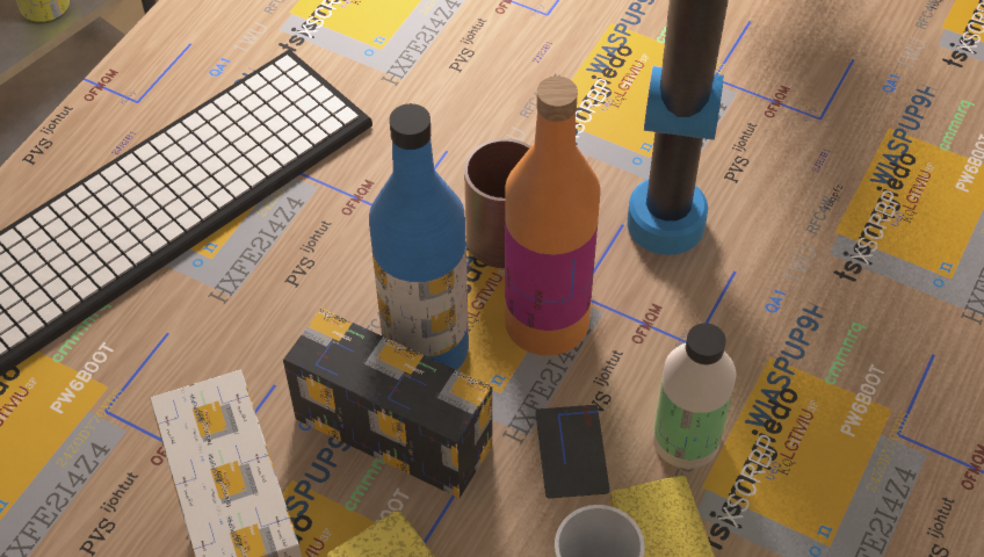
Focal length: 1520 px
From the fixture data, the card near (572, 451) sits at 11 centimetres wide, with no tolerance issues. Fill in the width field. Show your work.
Actual span = 11.0 cm (as stated)
Answer: 11.0 cm
